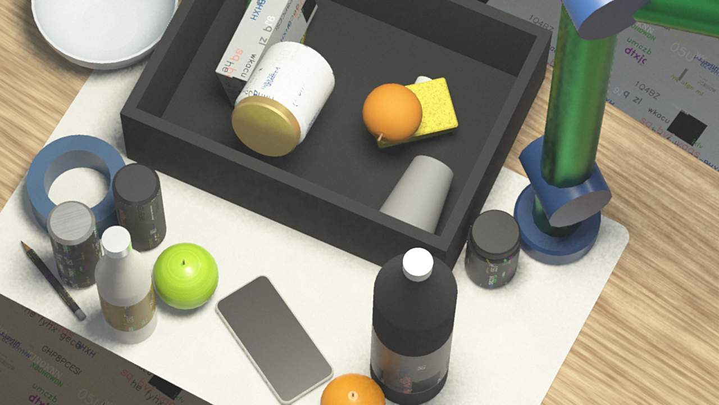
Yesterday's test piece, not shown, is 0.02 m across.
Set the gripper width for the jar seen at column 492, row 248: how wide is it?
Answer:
Looks like 0.06 m.
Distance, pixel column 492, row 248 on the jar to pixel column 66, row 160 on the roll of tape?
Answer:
Approximately 0.51 m.
